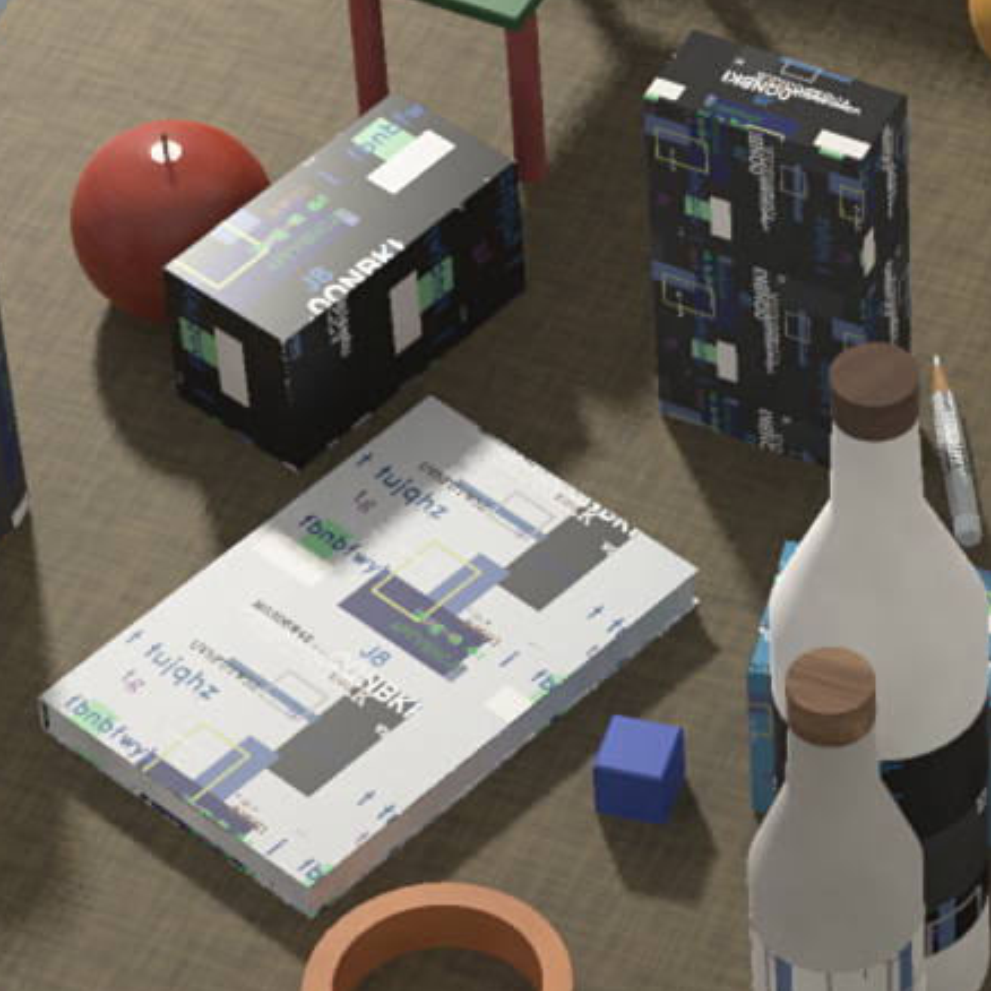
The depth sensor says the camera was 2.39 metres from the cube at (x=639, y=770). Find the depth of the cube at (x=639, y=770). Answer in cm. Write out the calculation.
Distance from the camera ≈ 239.0 cm (as stated)
So the depth is 239.0 cm.
